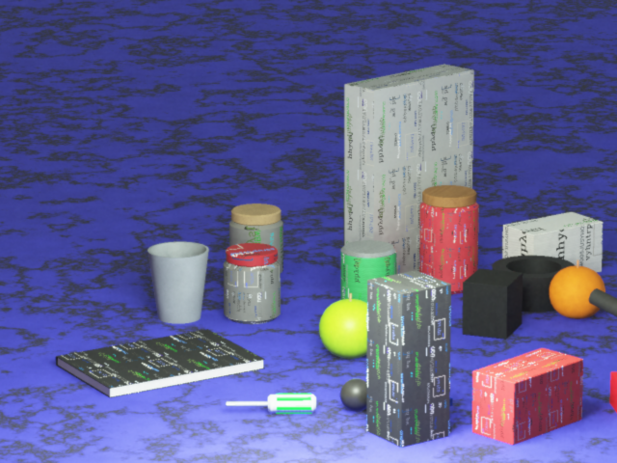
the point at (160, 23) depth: 563 cm
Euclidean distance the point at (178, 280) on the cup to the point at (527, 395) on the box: 63 cm
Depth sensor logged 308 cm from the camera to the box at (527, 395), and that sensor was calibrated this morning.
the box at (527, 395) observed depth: 308 cm
